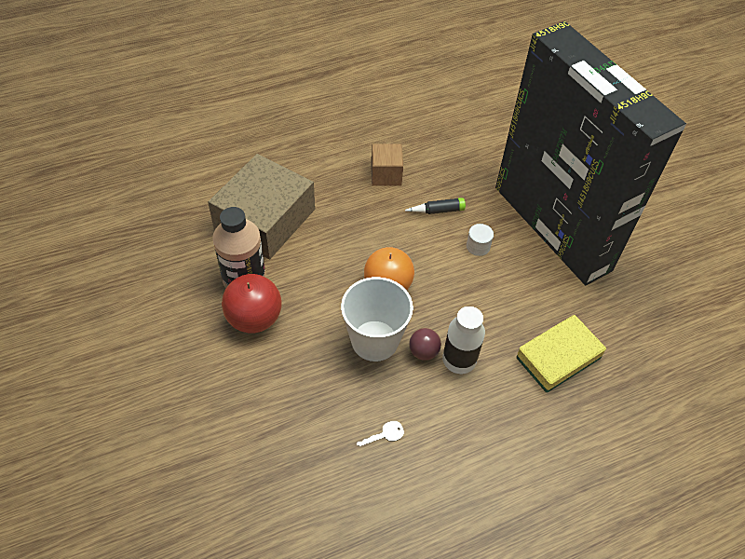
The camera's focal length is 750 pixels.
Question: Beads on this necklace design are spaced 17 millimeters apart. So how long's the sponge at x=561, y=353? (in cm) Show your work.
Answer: Distance ≈ 92.6 cm
Opposite edges: (529, 372), (592, 332)
Size in the image = √((592 − 529)² + (372 − 332)²) = 75 px
Physical size = distance × size in the image / focal length = 92.6 × 75 / 750 = 9.3 cm
